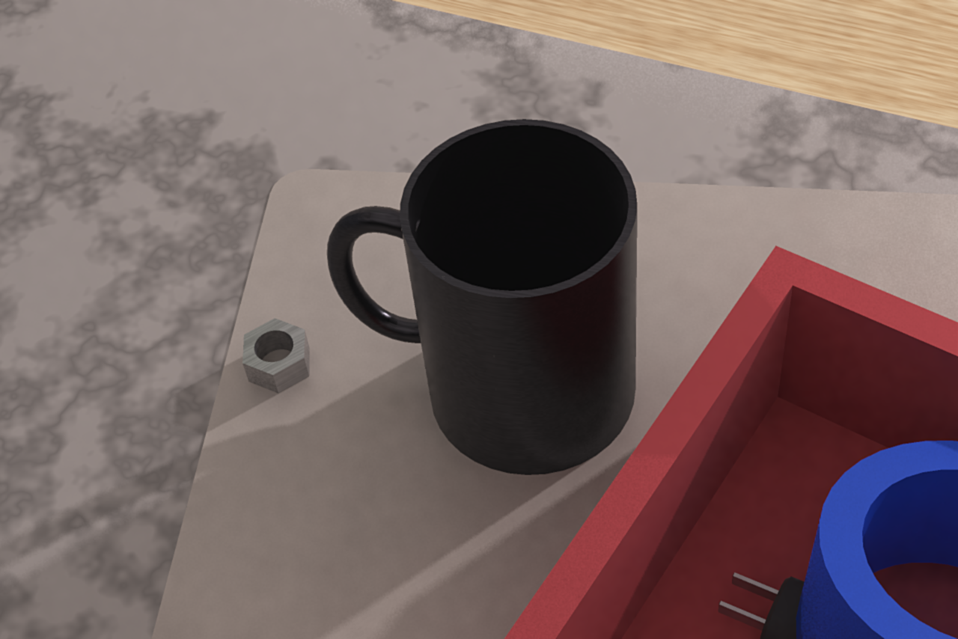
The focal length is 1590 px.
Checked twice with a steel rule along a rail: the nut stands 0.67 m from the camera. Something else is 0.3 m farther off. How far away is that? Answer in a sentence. It works out to 0.97 m.
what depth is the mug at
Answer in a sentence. The distance from the camera to the mug is 0.56 m.
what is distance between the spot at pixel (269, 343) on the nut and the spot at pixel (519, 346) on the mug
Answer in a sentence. The segment joining the spot at pixel (269, 343) on the nut and the spot at pixel (519, 346) on the mug has a length of 0.15 m.
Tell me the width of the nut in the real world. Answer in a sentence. Width-wise, the nut comes in at 0.028 m.
